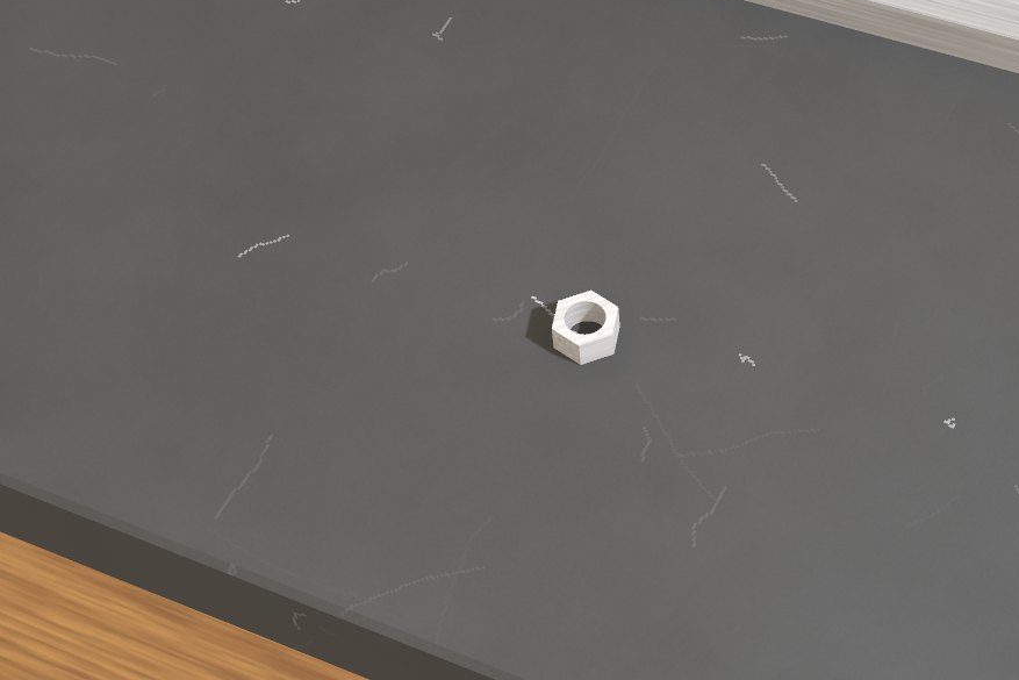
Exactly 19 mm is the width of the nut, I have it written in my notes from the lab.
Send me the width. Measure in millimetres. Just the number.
19

